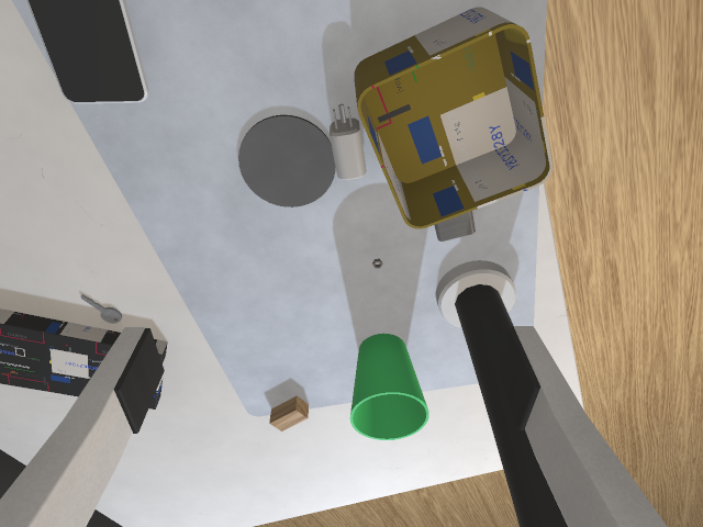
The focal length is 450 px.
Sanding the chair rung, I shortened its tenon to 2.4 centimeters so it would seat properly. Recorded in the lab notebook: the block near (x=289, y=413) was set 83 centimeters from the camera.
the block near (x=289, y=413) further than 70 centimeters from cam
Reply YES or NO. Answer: YES
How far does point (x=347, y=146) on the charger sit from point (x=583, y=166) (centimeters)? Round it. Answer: 176 centimeters
